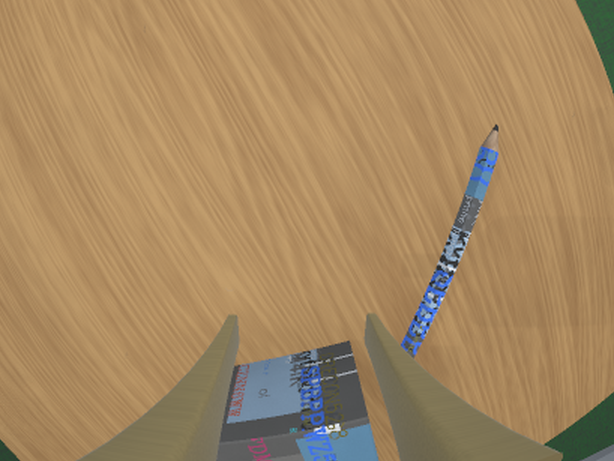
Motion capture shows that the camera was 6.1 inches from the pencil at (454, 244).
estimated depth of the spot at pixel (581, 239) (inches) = 6.6
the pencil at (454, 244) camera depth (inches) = 6.1
